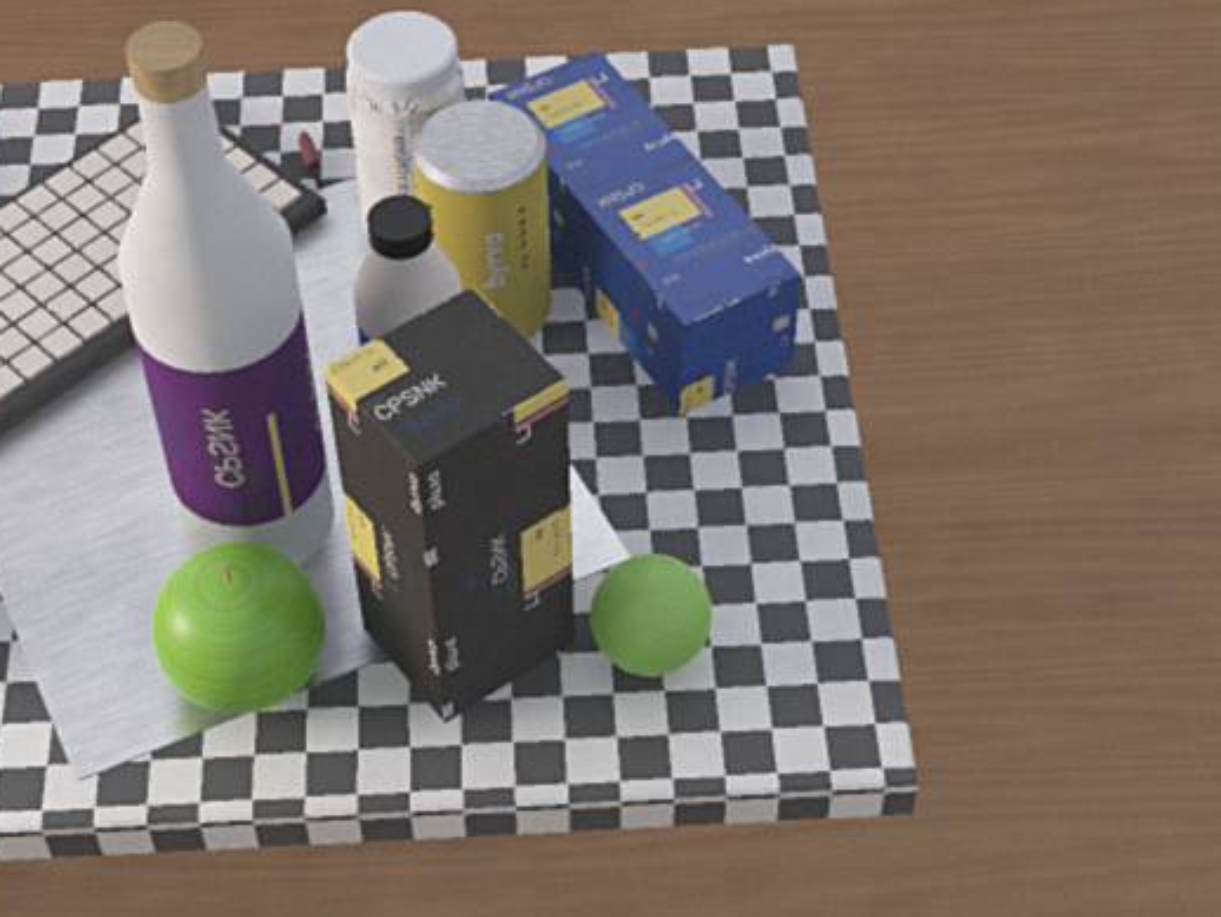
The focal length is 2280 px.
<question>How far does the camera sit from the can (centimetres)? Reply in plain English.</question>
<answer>The camera is separated from the can by 111.4 centimeters.</answer>
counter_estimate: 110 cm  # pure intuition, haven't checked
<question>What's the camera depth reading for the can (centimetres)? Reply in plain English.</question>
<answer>The range from the camera to the can is 111.4 centimeters.</answer>
